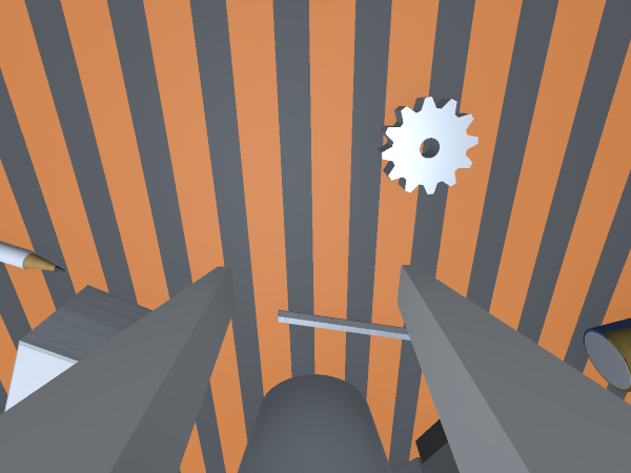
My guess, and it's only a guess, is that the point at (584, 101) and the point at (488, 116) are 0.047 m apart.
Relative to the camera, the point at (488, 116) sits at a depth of 0.116 m.
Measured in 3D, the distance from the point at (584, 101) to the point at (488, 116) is 0.032 m.
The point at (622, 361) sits 0.131 m from the camera.
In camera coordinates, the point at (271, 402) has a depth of 0.151 m.
